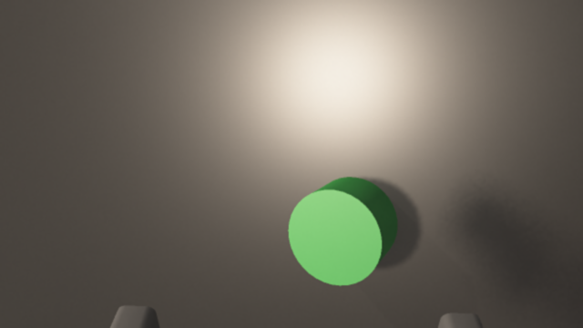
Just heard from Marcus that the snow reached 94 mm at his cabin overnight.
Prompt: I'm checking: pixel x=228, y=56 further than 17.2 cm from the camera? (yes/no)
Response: yes

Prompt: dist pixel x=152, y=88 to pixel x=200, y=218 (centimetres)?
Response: ~8.1 cm

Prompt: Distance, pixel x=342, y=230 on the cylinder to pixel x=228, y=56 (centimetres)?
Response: ~11.2 cm

